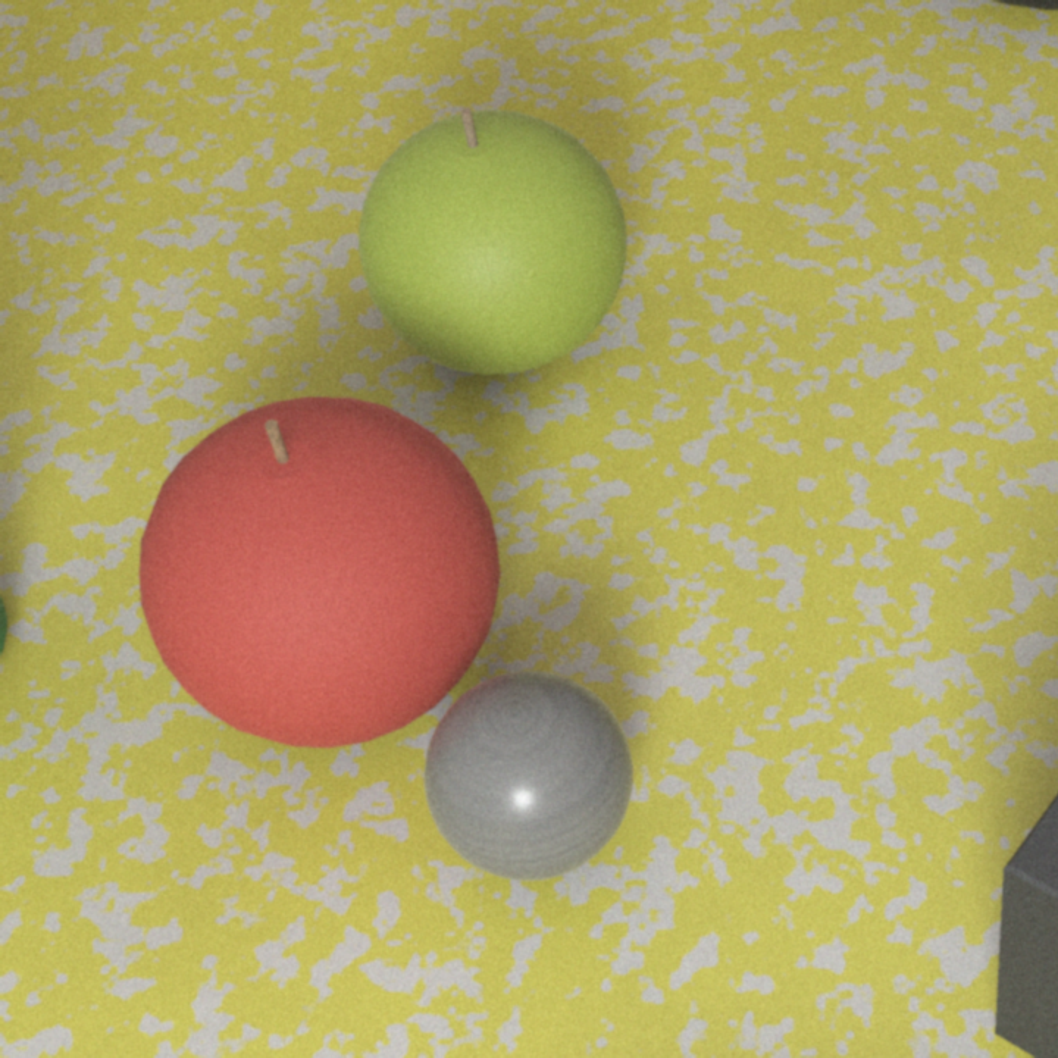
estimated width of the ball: 4.2 centimeters.
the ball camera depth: 39.5 centimeters.
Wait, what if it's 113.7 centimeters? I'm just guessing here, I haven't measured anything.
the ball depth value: 39.5 centimeters.
